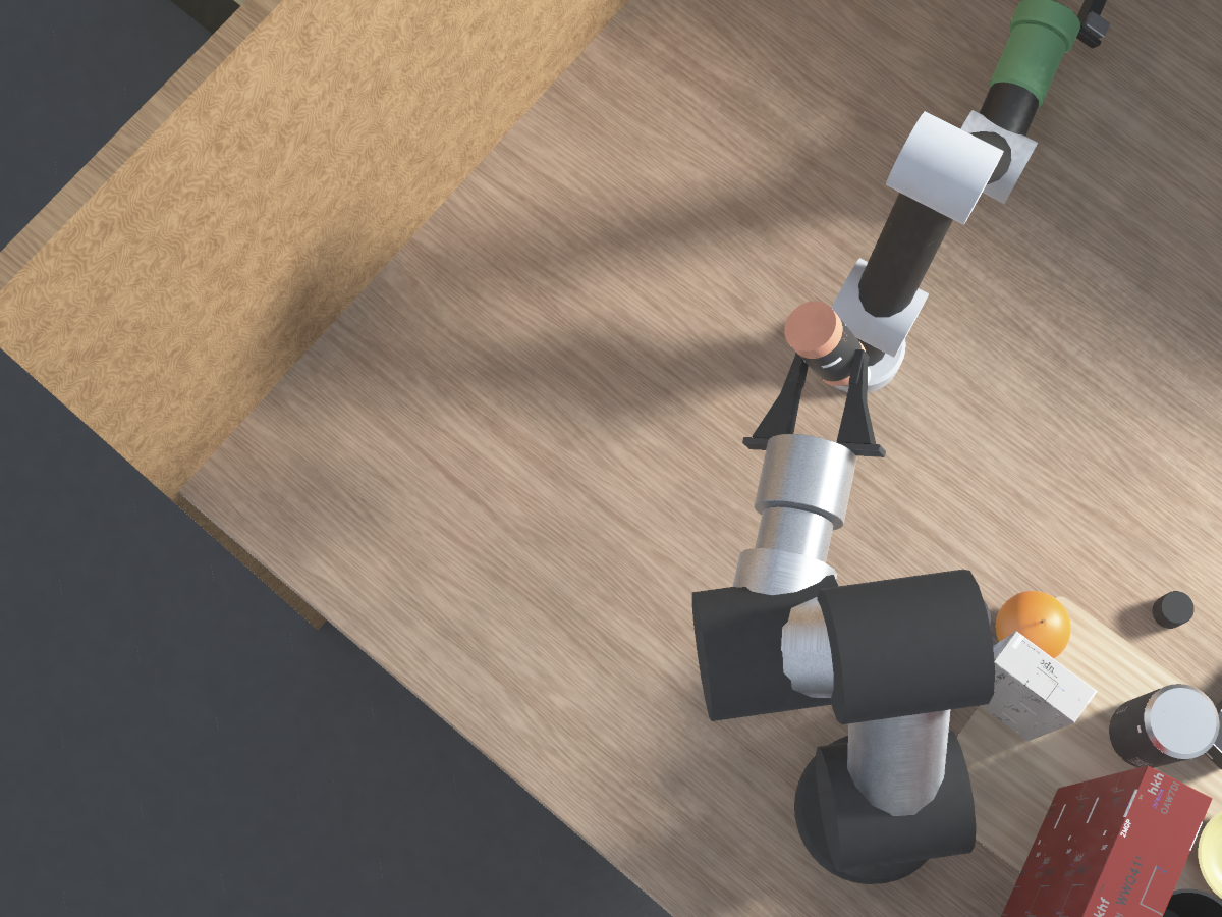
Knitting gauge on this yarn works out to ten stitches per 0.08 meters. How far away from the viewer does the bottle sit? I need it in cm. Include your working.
Real span ~ 7.2 cm
Edges: (794, 309), (850, 371)
Span in pixels = sqrt((850 - 794)**2 + (371 - 309)**2) = 84 px
Focal length ~ 1730 px
Distance = focal length * real span / span in pixels = 1730 * 7.2 / 84 = 148.3 cm
